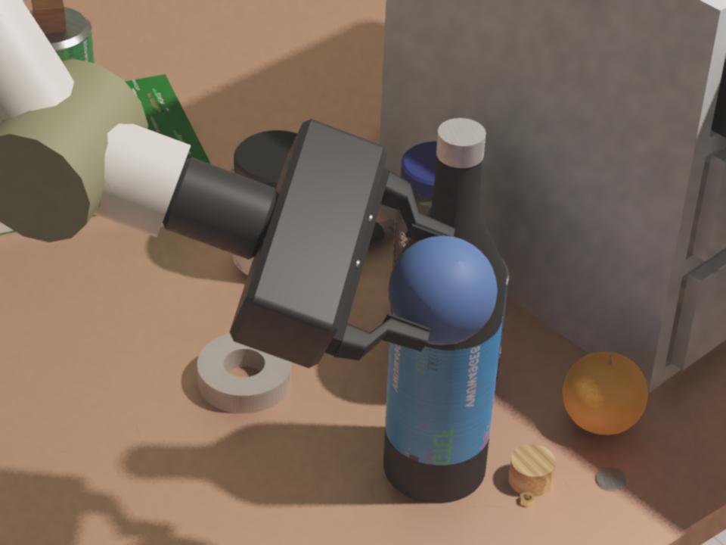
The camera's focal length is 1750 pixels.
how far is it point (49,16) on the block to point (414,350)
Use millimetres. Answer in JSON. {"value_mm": 475}
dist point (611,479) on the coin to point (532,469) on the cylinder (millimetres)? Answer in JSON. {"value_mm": 65}
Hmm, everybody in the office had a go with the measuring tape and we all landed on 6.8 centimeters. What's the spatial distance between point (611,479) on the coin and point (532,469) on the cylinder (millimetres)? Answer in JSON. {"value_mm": 68}
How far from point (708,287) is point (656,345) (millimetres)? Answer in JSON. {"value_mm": 63}
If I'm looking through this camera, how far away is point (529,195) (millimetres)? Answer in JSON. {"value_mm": 1432}
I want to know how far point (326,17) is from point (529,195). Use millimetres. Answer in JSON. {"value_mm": 500}
